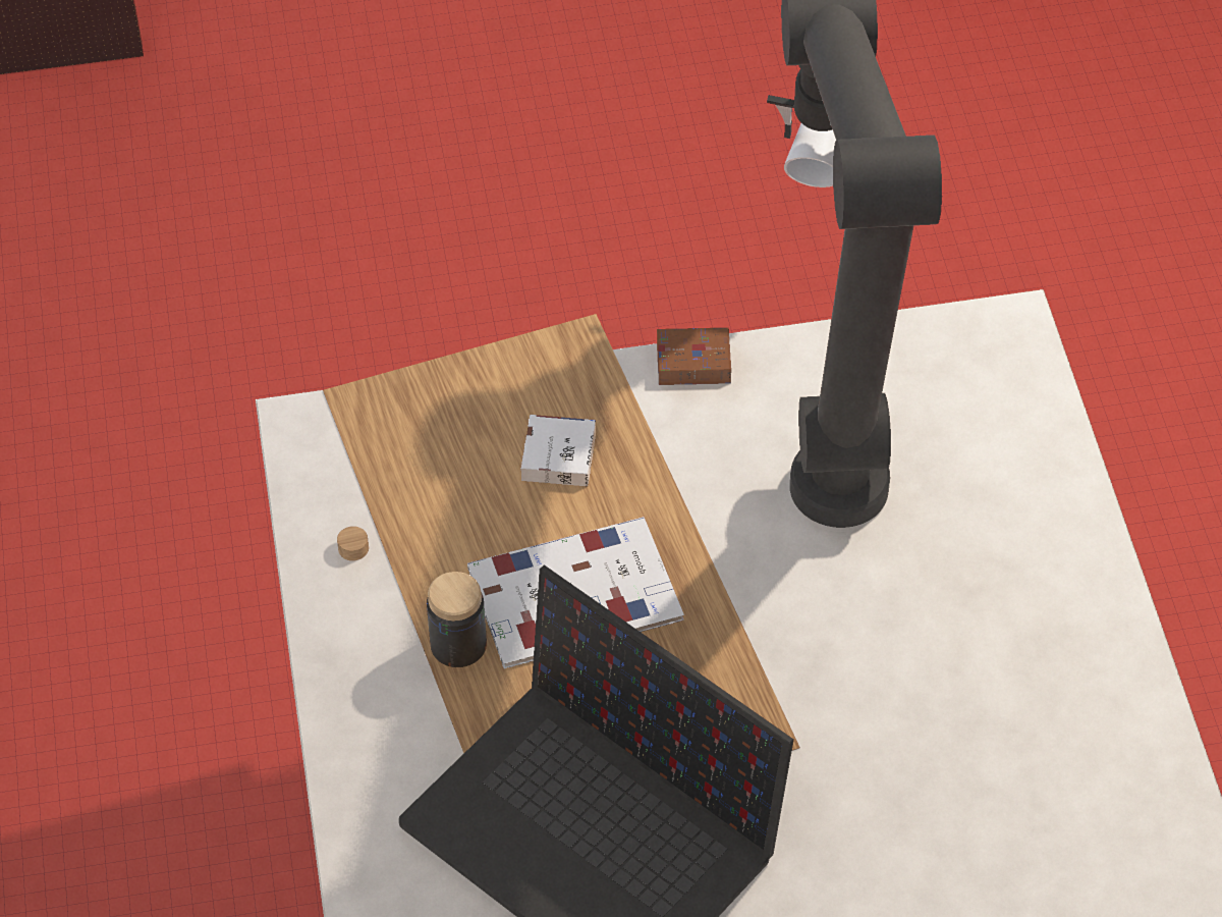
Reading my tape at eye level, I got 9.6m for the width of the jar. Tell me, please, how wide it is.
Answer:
Roughly 0.06m. The 9.6m figure must have the wrong number or unit.
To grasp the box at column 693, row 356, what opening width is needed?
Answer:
0.09m
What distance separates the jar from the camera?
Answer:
3.33m
